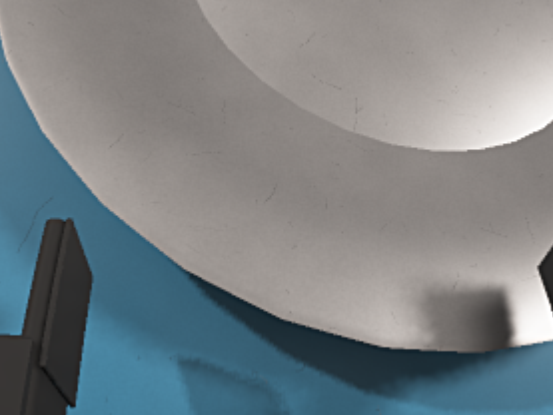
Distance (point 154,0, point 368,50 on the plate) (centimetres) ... 6.3
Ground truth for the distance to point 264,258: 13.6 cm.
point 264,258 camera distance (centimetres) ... 13.6
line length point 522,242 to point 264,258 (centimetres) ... 7.4
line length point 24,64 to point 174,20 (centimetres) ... 4.9
